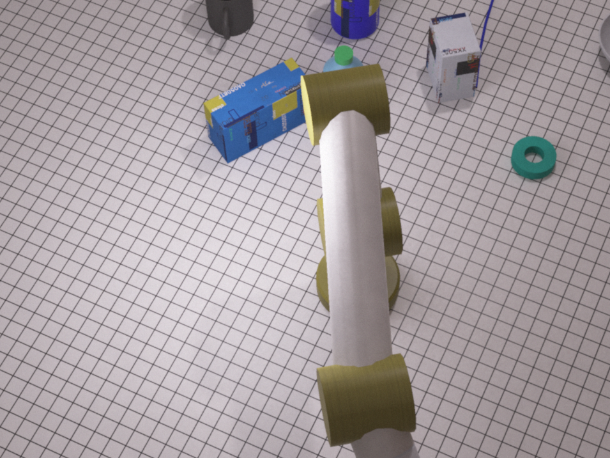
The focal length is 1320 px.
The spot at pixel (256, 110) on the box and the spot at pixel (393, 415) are 0.67 m apart.
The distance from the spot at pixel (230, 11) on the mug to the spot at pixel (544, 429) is 0.86 m.
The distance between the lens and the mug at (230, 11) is 2.21 m.
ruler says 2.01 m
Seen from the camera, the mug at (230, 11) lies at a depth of 2.01 m.
